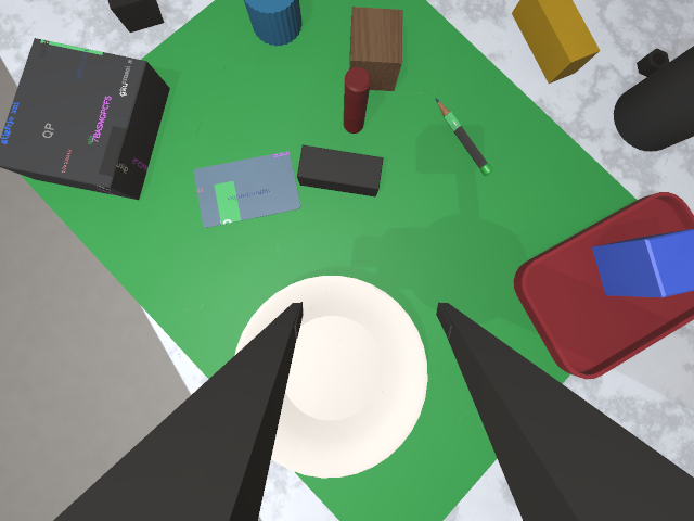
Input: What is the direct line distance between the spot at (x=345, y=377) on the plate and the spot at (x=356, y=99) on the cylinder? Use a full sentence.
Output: Measured point to point, the spot at (x=345, y=377) on the plate and the spot at (x=356, y=99) on the cylinder are 217 mm apart.
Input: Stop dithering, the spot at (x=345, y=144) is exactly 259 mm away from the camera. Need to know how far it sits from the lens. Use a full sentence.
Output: The distance between the lens and the spot at (x=345, y=144) is 259 mm.
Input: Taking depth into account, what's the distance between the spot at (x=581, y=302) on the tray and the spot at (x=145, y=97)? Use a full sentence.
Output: From the spot at (x=581, y=302) on the tray to the spot at (x=145, y=97) it is 435 mm.
